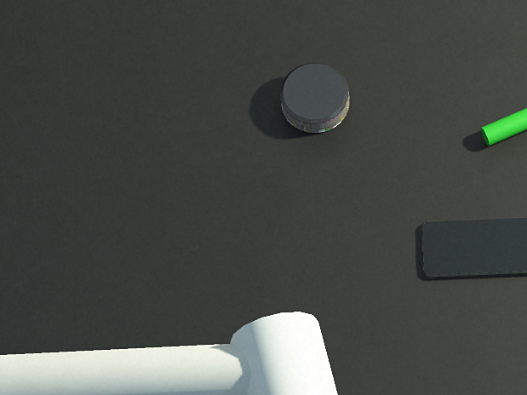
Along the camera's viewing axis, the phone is 390 centimeters out.
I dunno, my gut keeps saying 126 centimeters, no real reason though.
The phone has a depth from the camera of 390 centimeters.
